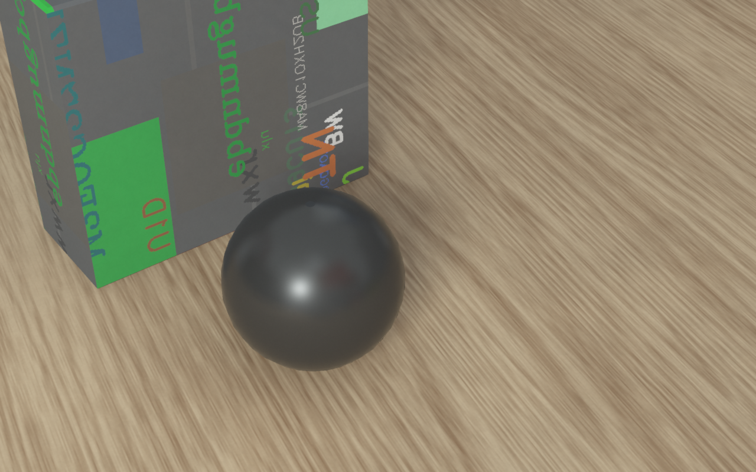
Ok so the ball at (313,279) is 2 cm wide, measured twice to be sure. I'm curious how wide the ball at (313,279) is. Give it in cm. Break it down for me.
Real size = 2.0 cm (from the question)
No estimate is needed, so the answer is 2.0 cm.
